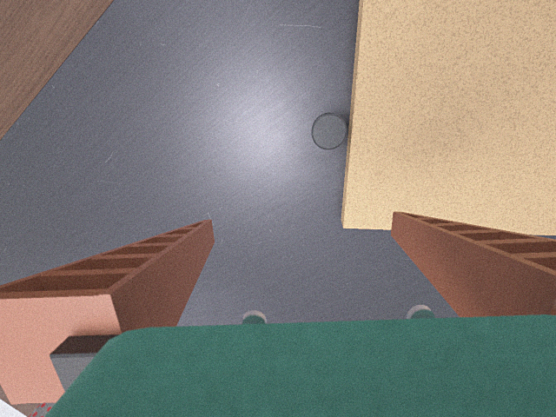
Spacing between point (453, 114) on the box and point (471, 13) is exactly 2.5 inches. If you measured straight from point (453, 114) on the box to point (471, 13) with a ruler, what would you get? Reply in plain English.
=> The 3D distance between point (453, 114) on the box and point (471, 13) comes to 2.5 inches.
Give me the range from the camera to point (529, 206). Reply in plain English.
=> The range from the camera to point (529, 206) is 8 inches.
